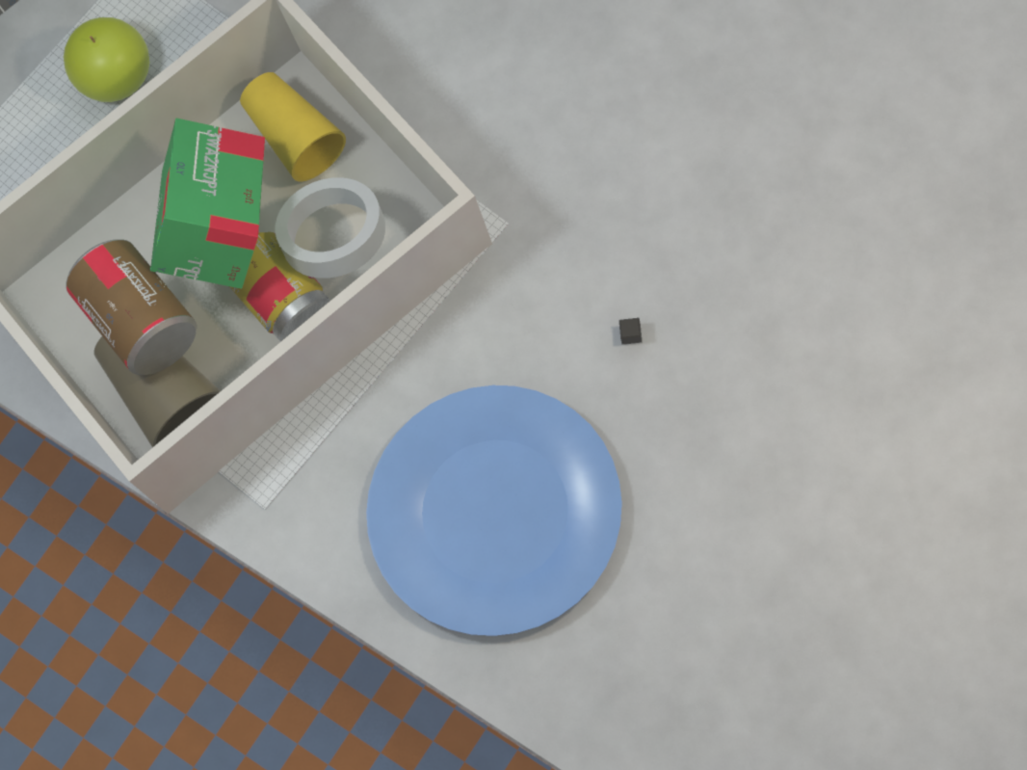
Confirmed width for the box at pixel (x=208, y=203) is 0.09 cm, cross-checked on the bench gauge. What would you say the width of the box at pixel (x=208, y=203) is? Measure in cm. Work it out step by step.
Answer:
0.09 cm can't be right, so I'll go by the picture.
Distance ~ 184.6 cm
Opposite edges: (159, 193), (259, 213)
Apparent size = sqrt((259 - 159)**2 + (213 - 193)**2) = 102 px
Focal length ~ 2050 px
Physical size = distance * apparent size / focal length = 184.6 * 102 / 2050 = 9.2 cm
